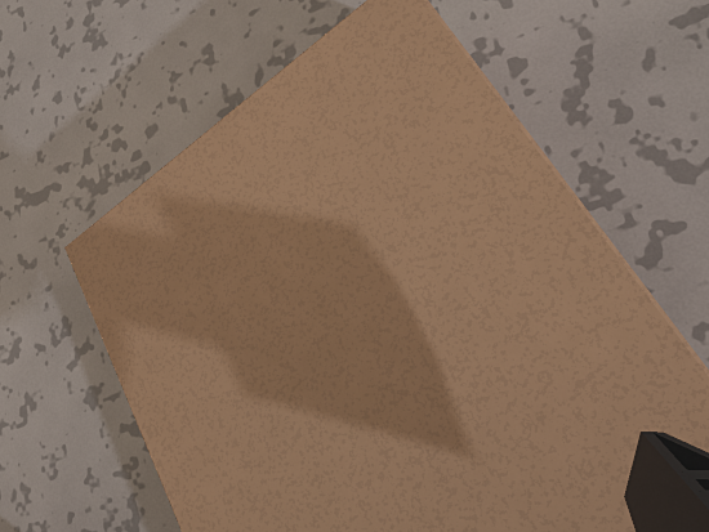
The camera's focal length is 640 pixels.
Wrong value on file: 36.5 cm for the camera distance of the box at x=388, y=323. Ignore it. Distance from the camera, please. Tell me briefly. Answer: Relative to the camera, the box at x=388, y=323 sits at a depth of 13.6 cm.
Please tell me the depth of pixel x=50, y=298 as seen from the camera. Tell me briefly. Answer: Pixel x=50, y=298 sits 22.6 cm from the camera.
